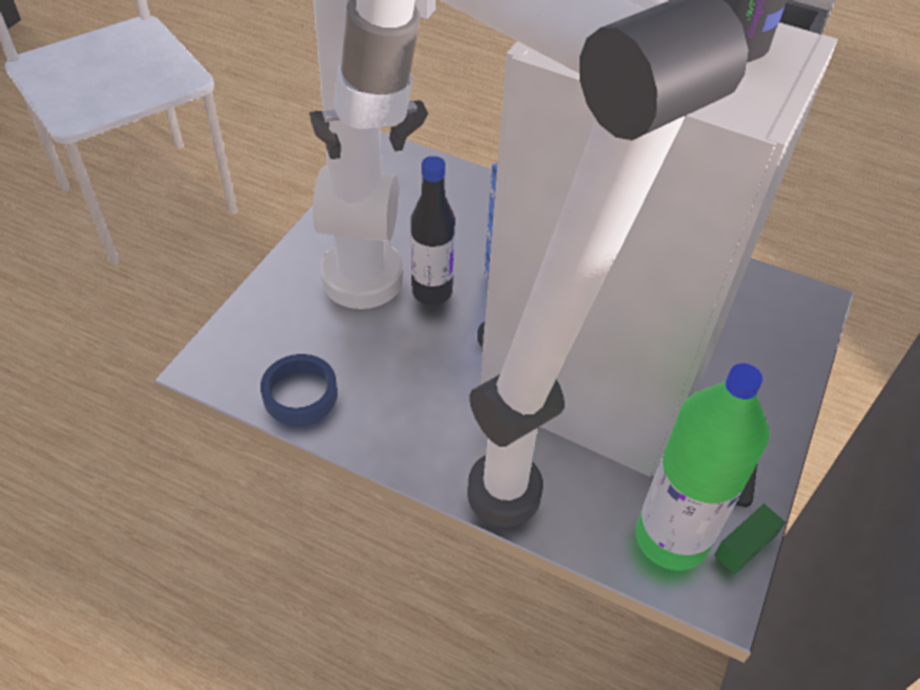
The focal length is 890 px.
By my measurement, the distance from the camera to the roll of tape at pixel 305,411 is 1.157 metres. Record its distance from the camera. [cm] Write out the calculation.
Depth = 115.7 cm (as stated)
There's nothing to calculate: the depth is 115.7 cm.
